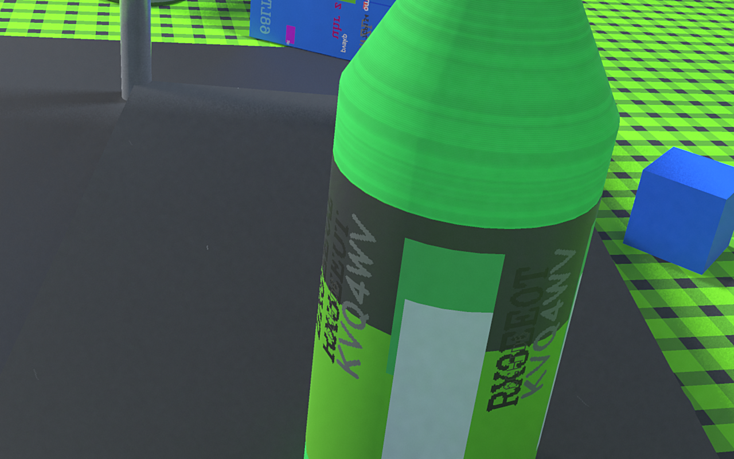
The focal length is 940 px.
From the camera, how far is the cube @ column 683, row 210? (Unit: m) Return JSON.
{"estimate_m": 0.43}
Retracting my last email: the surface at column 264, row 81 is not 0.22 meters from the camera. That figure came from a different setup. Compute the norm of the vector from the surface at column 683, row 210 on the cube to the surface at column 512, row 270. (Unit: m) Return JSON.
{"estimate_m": 0.25}
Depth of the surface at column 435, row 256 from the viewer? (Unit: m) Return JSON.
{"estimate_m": 0.21}
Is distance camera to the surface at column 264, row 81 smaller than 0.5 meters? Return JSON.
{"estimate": false}
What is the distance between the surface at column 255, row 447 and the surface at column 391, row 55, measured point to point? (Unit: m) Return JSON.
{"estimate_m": 0.14}
